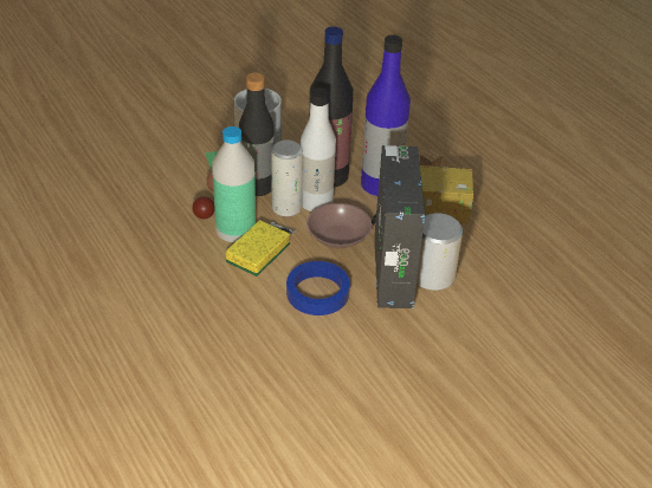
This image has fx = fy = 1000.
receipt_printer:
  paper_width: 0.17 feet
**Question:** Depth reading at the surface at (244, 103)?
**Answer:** Roughly 6.2 feet

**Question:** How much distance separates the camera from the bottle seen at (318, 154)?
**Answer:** Roughly 5.5 feet

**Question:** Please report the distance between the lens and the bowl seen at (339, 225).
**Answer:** Roughly 5.7 feet

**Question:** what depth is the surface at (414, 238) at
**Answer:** Roughly 4.9 feet

